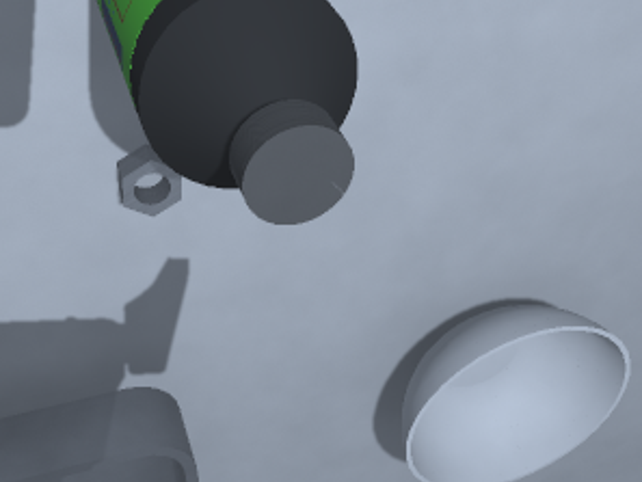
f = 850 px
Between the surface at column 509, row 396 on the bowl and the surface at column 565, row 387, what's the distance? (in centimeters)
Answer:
3.5
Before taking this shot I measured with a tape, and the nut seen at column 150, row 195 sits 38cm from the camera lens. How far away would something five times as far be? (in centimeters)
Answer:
190
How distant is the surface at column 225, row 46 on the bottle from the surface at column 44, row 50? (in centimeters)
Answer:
13.3
